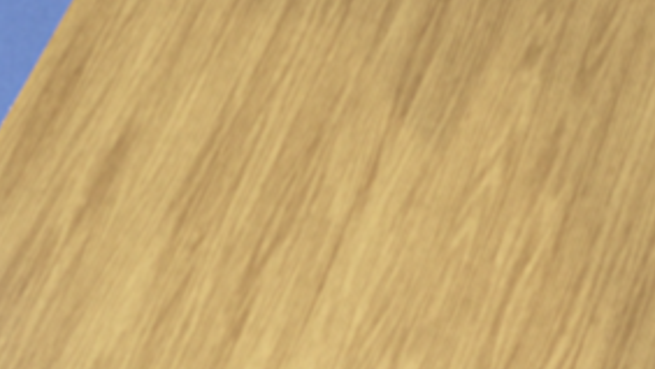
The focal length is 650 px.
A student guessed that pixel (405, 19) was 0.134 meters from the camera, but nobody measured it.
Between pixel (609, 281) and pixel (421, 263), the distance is 0.102 meters.
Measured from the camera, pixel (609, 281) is 0.324 meters away.
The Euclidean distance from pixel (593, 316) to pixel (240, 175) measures 0.212 meters.
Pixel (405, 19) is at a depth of 0.399 meters.
